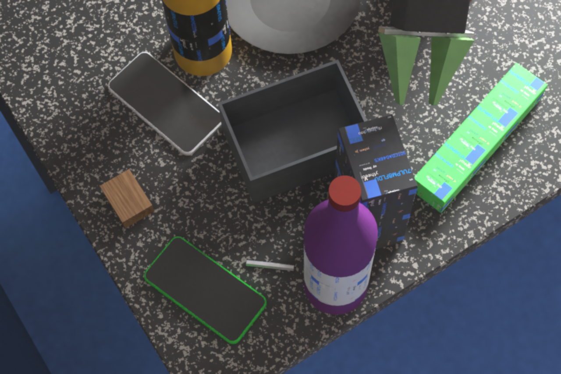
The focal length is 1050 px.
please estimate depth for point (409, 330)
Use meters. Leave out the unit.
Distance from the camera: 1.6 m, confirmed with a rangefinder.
1.6
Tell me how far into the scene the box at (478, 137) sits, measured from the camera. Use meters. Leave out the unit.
0.95
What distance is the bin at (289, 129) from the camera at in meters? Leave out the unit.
0.98
